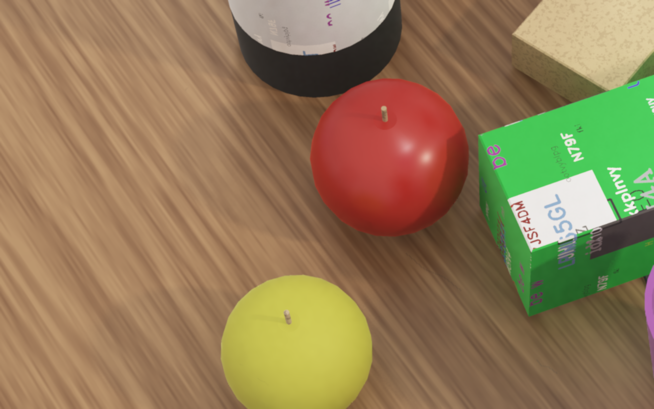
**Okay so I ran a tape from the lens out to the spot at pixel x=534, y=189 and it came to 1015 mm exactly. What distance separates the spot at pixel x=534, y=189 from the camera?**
1015 mm

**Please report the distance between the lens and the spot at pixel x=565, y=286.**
Approx. 1057 mm

